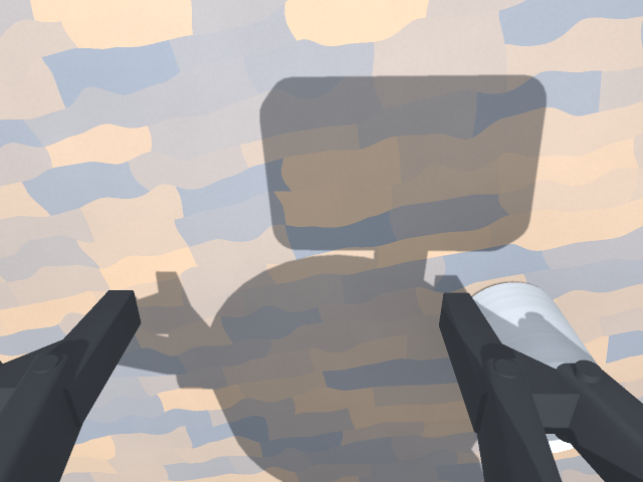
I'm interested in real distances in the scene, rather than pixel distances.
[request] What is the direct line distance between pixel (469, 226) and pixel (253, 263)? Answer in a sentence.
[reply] The Euclidean distance from pixel (469, 226) to pixel (253, 263) measures 63 mm.
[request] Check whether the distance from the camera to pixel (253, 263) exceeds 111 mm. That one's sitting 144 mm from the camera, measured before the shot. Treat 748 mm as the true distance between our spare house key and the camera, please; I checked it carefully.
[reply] yes
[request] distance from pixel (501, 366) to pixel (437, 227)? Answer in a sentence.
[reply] A string stretched from pixel (501, 366) to pixel (437, 227) would measure 53 mm.
